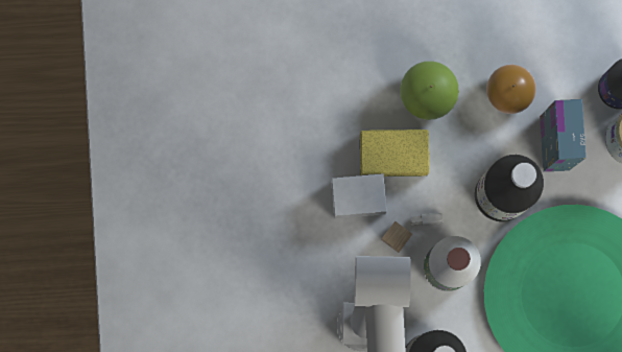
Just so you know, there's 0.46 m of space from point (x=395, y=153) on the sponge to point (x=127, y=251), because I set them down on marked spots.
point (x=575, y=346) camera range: 3.49 m
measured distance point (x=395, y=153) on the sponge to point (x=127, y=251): 0.46 m
